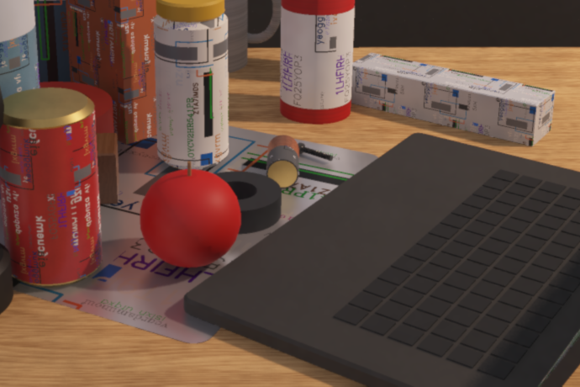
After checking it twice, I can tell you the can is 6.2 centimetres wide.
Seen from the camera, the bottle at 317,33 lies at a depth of 93.5 centimetres.
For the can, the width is 6.2 centimetres.
